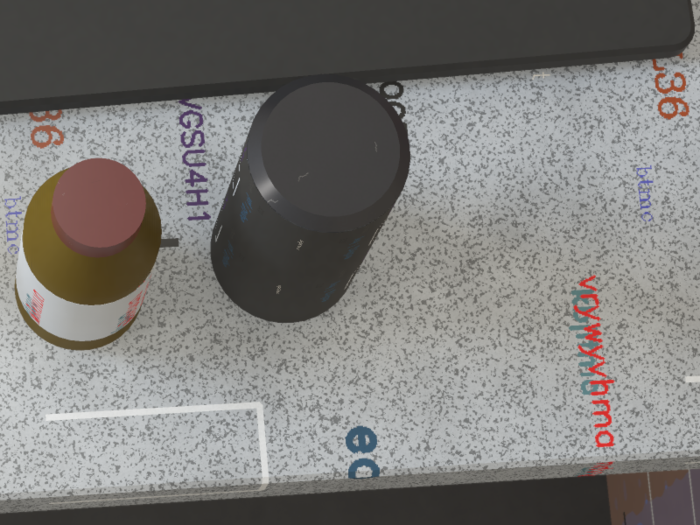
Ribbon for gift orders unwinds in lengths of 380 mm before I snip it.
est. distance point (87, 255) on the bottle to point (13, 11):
146 mm.
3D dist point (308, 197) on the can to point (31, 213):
100 mm.
